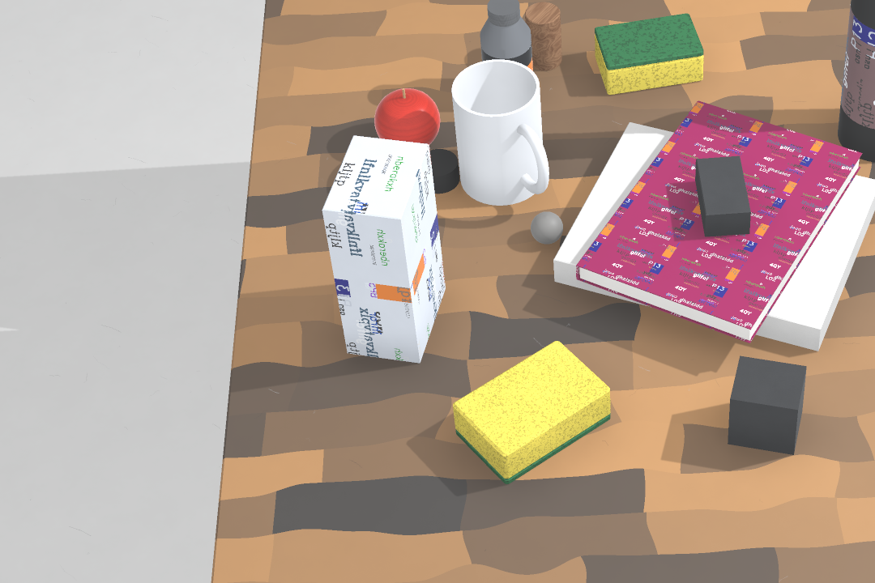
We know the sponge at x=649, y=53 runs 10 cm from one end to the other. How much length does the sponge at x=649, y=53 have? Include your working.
Physical size: about 10.0 cm (from the question)
There's nothing to calculate: the length is 10.0 cm.
